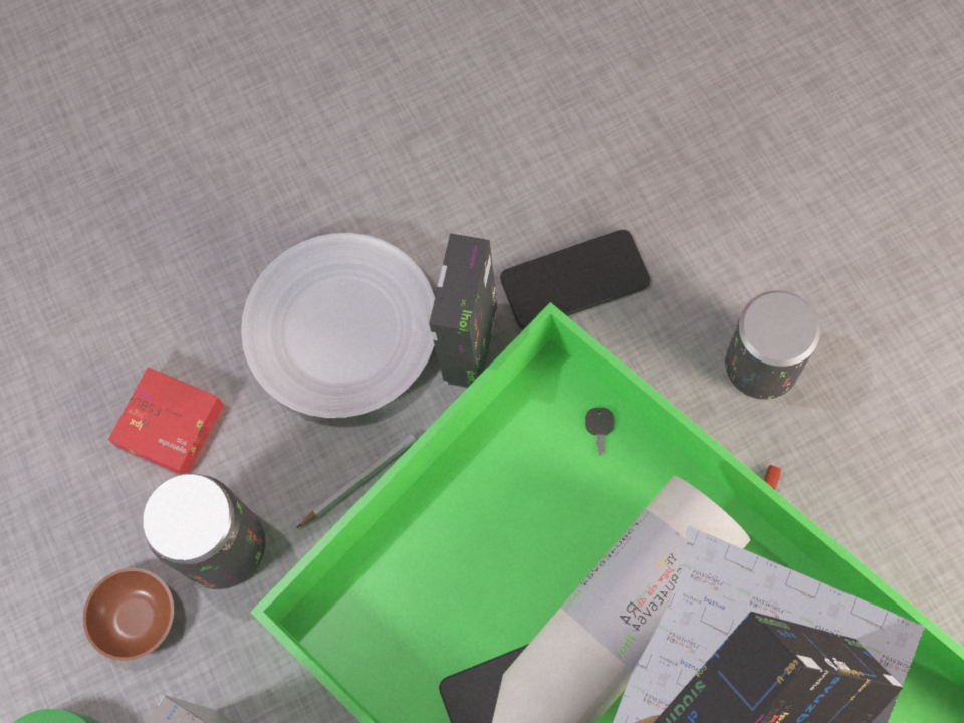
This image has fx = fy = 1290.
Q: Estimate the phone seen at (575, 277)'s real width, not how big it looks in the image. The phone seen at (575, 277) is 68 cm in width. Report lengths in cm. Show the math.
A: 68 cm can't be right, so I'll go by the picture.
Depth: about 131.8 cm
Endpoints: (564, 249), (585, 309)
Apparent size = sqrt((585 - 564)^2 + (309 - 249)^2) = 64 px
Physical size = depth * apparent size / focal length = 131.8 * 64 / 1290 = 6.5 cm
